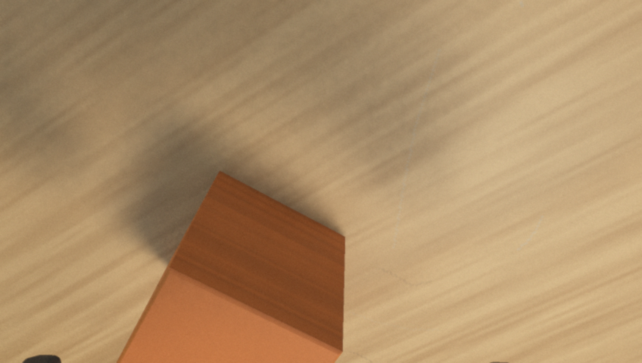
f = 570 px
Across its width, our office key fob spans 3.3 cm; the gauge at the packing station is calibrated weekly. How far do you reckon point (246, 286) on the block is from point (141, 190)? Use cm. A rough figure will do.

5 cm

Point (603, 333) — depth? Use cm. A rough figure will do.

16 cm

